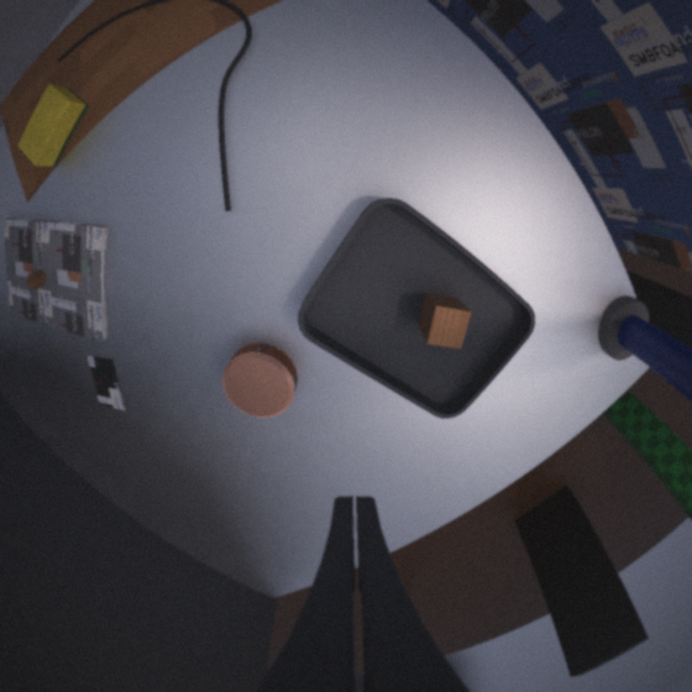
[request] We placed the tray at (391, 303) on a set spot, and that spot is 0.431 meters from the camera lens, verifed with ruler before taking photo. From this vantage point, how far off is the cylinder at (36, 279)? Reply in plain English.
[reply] The depth is 0.381 meters.
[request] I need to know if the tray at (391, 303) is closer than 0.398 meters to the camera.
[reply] no
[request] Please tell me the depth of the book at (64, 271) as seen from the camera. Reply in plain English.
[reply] 0.402 meters.
